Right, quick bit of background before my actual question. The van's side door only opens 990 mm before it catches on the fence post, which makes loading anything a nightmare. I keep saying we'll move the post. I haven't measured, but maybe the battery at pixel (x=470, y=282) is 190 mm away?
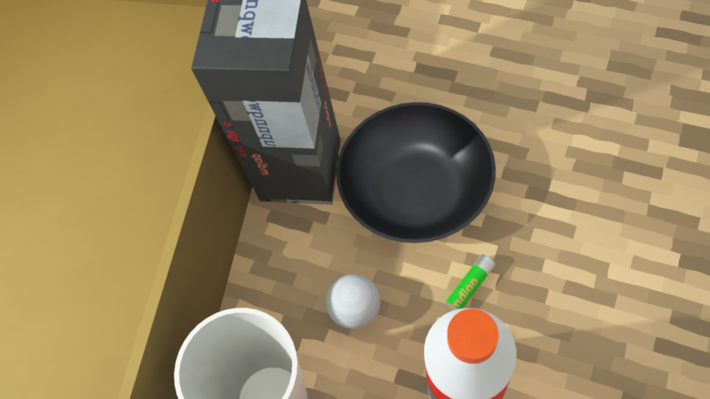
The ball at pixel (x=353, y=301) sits 557 mm from the camera.
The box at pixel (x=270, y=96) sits 491 mm from the camera.
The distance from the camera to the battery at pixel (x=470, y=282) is 582 mm.
